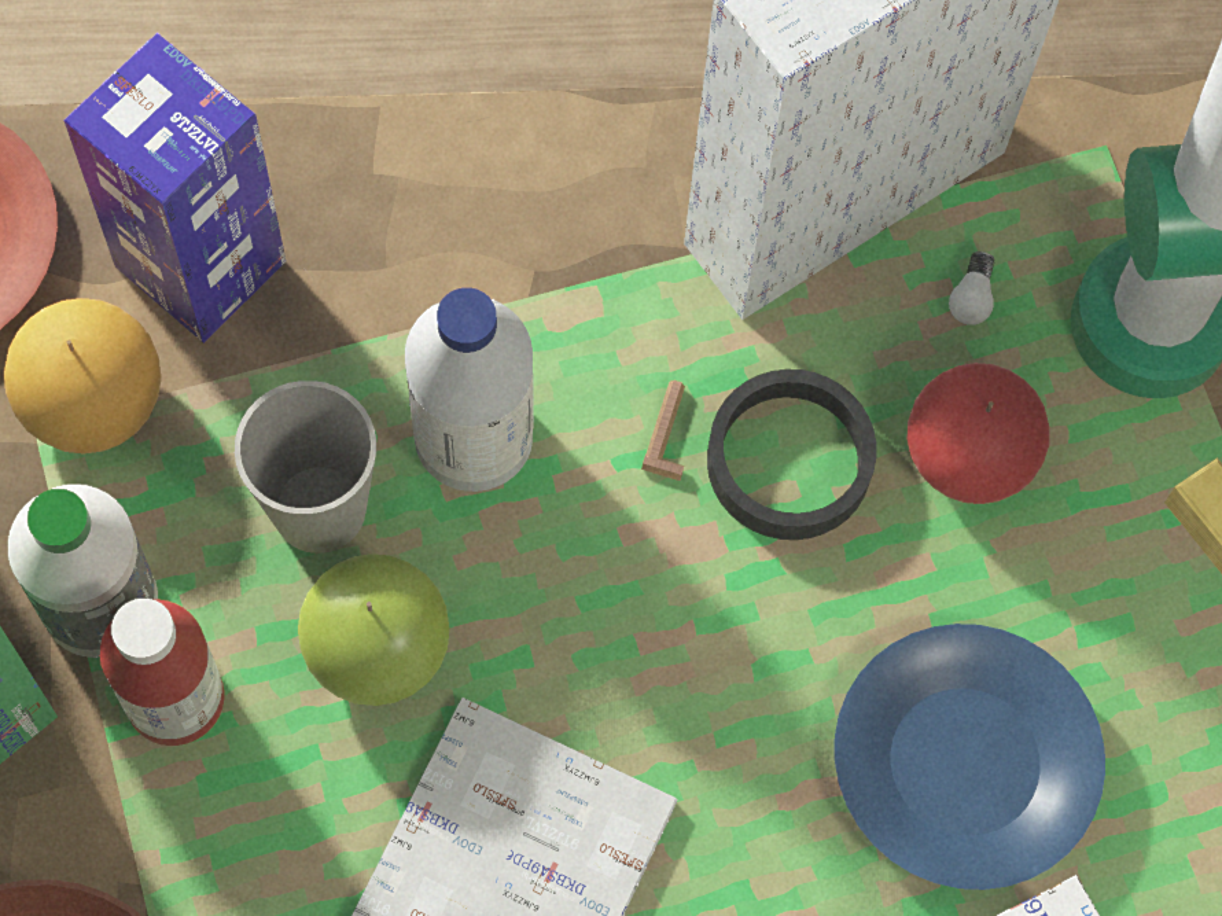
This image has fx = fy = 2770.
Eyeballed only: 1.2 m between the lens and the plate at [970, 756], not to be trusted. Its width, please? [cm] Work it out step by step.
Depth ≈ 145.2 cm
Edges: (835, 756), (1104, 756)
Size in the image = 1104 - 835 = 269 px
Actual size = depth · size in the image / focal length = 145.2 · 269 / 2770 = 14.1 cm
